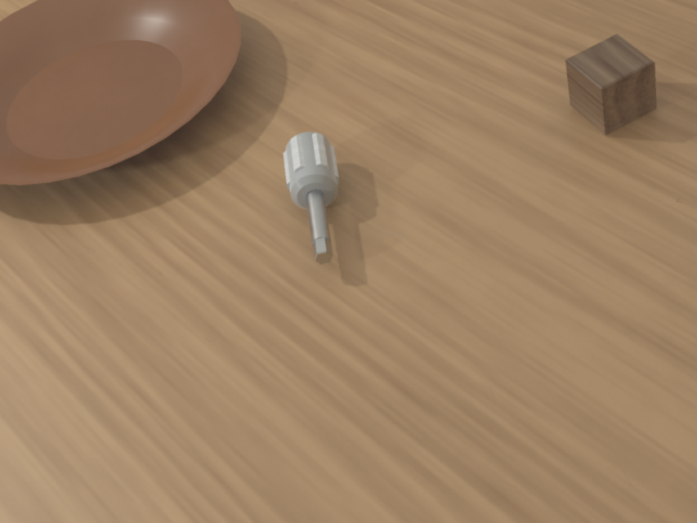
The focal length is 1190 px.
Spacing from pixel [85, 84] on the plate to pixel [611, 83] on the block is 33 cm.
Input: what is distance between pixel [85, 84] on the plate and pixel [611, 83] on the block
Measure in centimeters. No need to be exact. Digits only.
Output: 33
